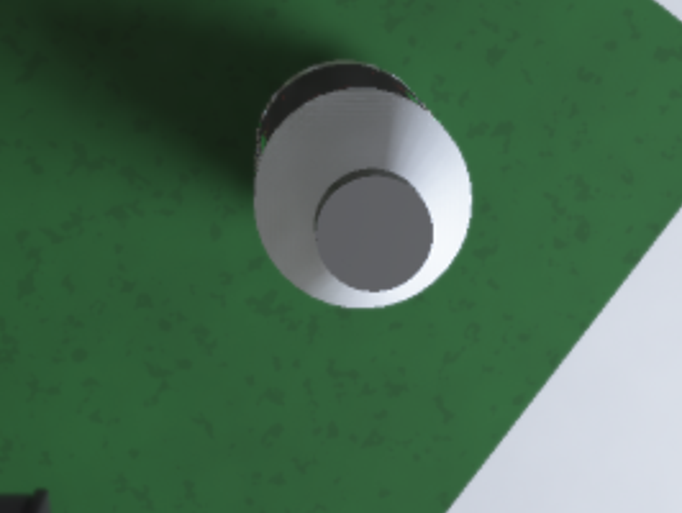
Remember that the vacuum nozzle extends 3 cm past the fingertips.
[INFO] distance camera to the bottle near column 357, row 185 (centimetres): 42
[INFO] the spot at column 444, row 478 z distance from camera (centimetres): 60
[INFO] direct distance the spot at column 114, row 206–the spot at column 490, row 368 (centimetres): 15
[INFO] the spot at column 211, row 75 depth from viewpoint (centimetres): 57
